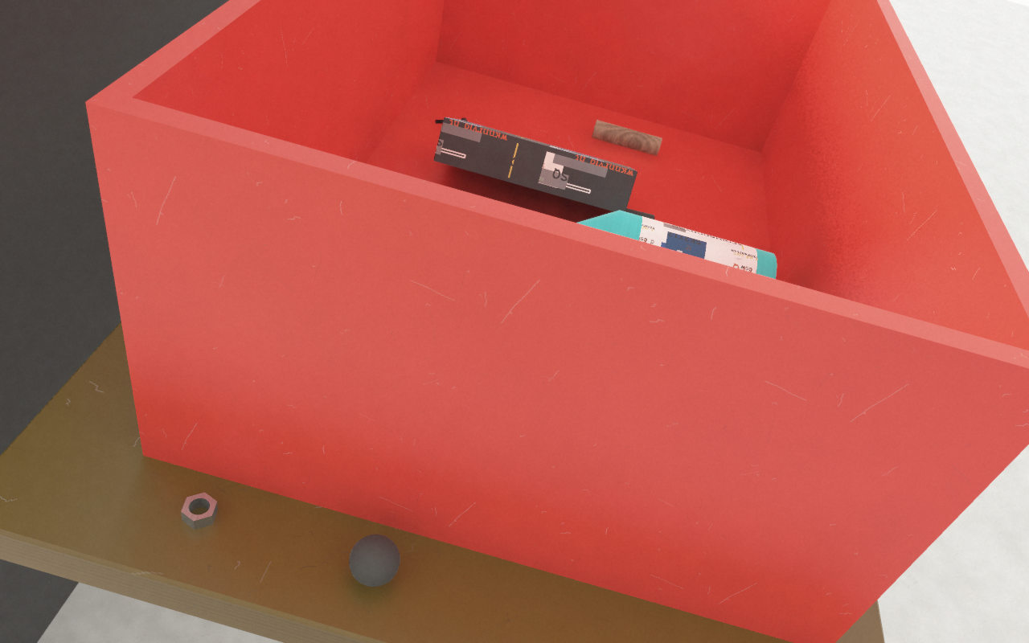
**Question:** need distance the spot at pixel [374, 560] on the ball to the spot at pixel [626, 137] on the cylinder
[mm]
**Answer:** 552 mm.

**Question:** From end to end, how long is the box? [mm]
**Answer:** 164 mm.

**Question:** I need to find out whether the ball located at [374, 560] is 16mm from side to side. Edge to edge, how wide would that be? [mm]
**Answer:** 26 mm.

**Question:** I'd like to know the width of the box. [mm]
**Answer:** 37 mm.

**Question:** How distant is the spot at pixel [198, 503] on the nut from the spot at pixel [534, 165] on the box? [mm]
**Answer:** 372 mm.

